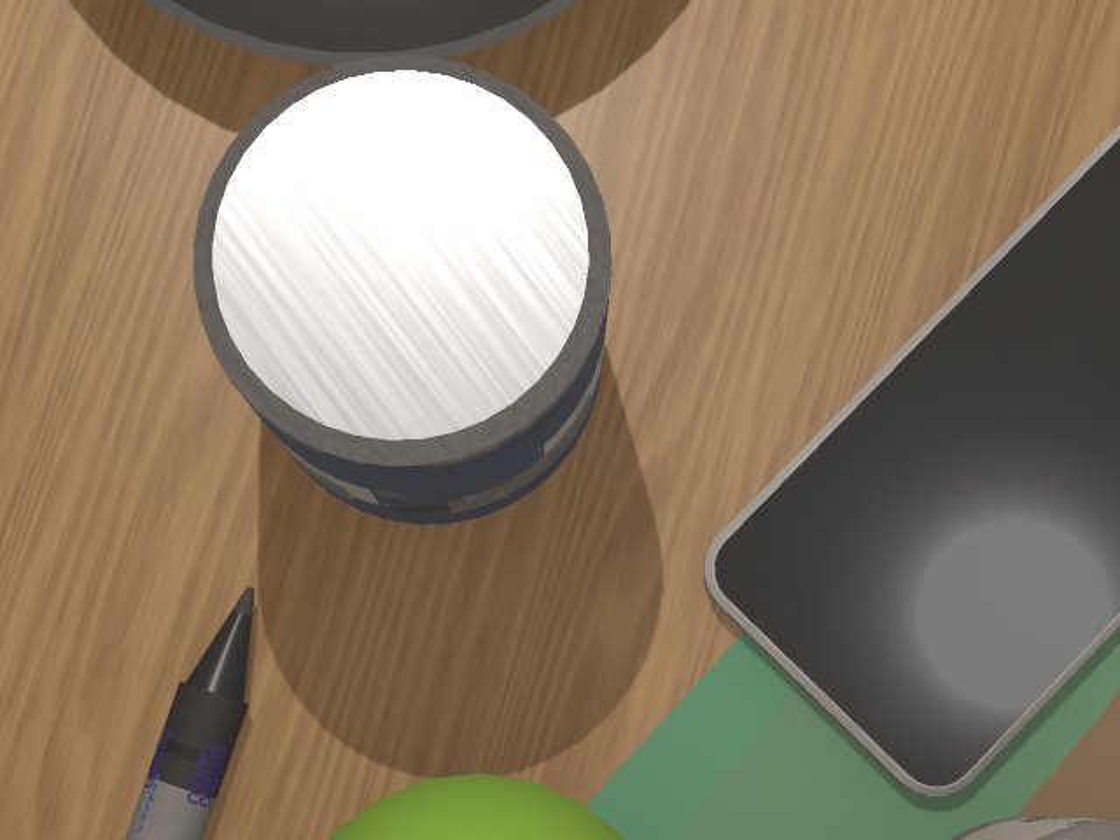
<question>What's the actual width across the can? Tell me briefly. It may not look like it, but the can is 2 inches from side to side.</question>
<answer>2 inches</answer>
